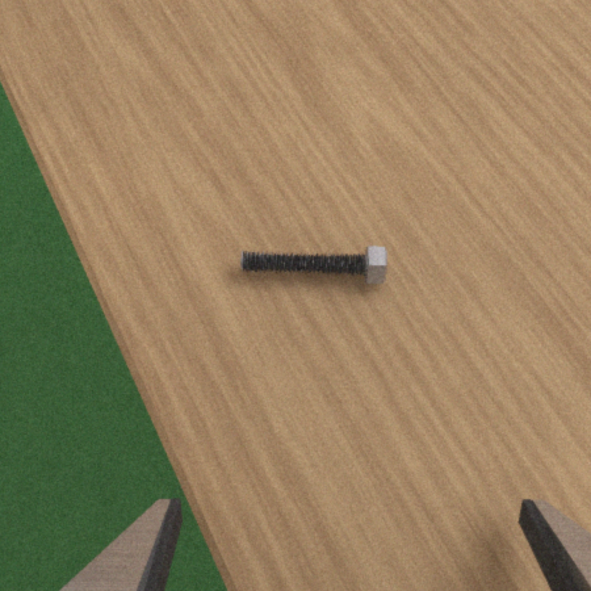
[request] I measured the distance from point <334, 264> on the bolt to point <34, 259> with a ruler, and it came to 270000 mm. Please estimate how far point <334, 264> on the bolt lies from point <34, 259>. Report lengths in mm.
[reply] I think there's been a mix-up: it looks like 1096 mm, not 270000 mm.
